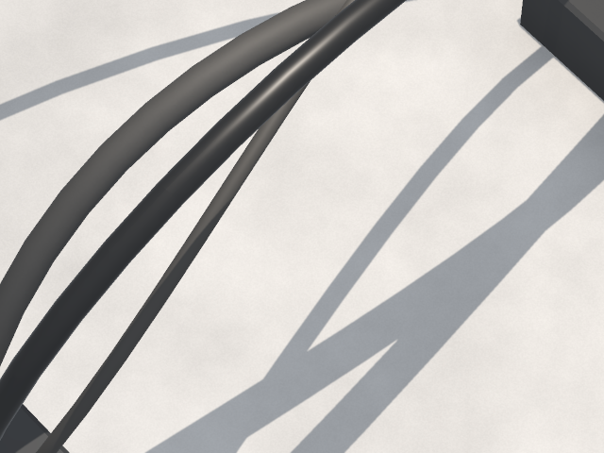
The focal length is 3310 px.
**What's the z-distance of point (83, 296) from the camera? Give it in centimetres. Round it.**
Looks like 103 cm.

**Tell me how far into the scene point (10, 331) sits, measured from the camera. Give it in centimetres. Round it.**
That's 111 cm.

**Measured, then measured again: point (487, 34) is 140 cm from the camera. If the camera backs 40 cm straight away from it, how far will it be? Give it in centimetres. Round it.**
That would be 180 cm.

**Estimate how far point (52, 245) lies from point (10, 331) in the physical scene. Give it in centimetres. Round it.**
Straight line: 4 cm.

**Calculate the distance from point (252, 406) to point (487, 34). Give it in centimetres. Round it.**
It comes to 20 cm.

